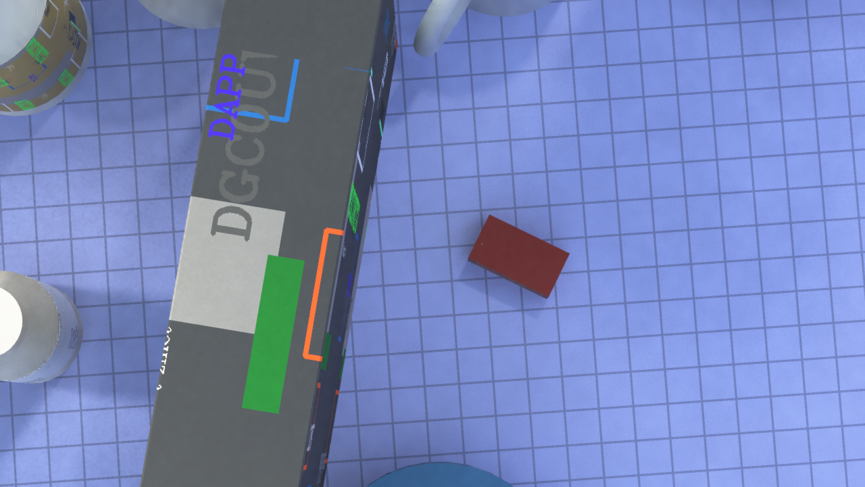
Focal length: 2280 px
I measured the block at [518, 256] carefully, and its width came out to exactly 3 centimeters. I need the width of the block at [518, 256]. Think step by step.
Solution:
Actual span ≈ 3.0 cm, as given
There's nothing to calculate: the width is 3.0 cm.
